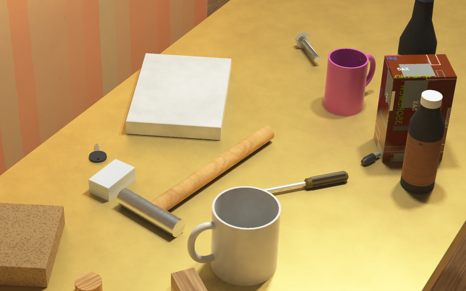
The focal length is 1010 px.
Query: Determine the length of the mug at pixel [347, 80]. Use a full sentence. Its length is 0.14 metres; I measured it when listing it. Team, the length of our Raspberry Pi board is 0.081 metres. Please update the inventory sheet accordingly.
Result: The longest visible dimension of the mug at pixel [347, 80] is 0.14 metres.
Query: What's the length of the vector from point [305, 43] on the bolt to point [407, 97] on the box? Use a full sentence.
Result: A straight line from point [305, 43] on the bolt to point [407, 97] on the box would be 0.46 metres long.
